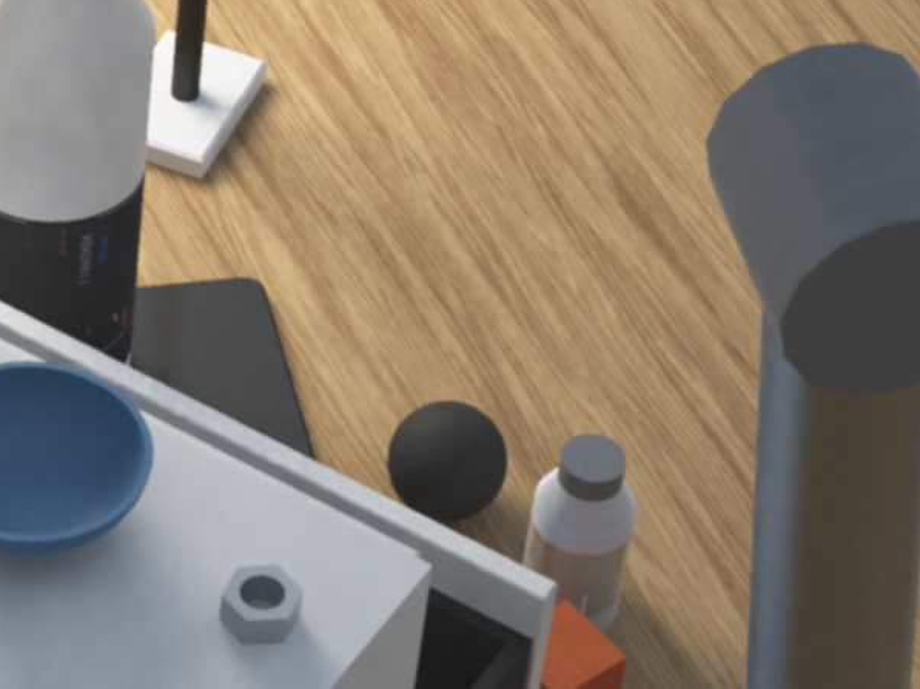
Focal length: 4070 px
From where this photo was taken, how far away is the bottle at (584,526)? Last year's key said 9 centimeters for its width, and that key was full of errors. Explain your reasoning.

Physical size ≈ 4.6 cm
Edge pixels: (530, 519), (630, 538)
Size in the image = √((630 - 530)² + (538 - 519)²) = 102 px
Depth = focal length × physical size / size in the image = 4070 × 4.6 / 102 = 183.5 cm
